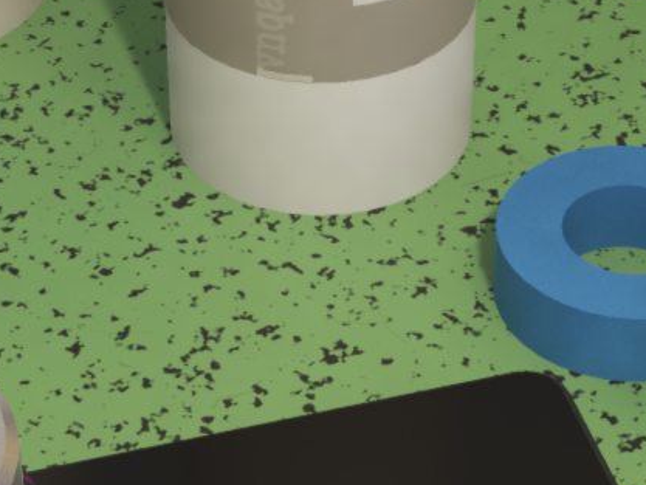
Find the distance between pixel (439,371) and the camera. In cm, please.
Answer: approximately 63 centimetres
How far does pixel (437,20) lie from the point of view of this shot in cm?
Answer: approximately 64.9 centimetres
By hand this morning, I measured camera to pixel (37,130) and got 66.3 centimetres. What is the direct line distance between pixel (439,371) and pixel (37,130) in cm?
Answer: approximately 12.6 centimetres
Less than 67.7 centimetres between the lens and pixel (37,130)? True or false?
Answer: true
